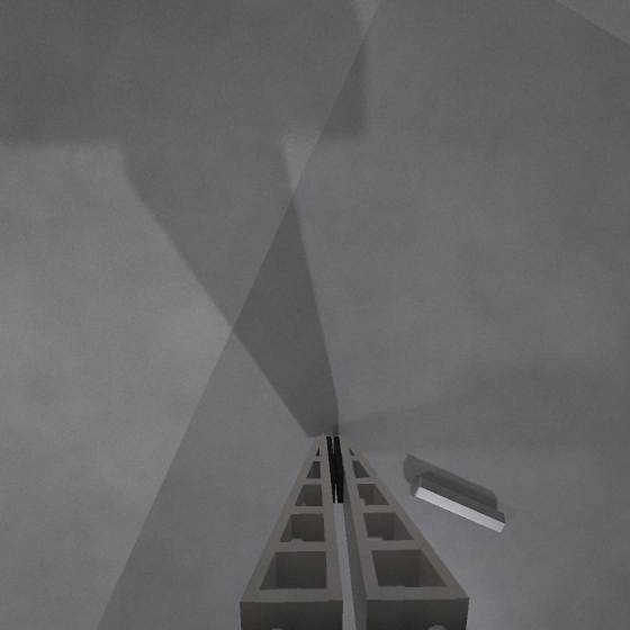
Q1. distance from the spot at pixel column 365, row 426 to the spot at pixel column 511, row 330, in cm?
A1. 7.5 centimetres

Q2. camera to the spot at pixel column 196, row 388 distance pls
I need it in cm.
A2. 17.6 centimetres

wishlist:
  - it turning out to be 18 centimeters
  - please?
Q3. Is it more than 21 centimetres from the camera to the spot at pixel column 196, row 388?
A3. no

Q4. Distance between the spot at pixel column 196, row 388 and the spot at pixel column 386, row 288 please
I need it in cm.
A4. 9 centimetres

